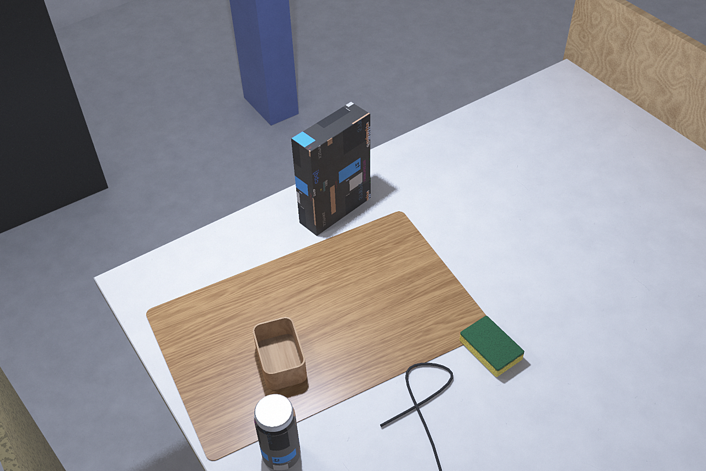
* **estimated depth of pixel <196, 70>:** 360.4 cm
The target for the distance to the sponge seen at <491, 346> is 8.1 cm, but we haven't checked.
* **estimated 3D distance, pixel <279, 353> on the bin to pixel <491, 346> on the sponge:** 38.8 cm
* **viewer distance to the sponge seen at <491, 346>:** 141.5 cm
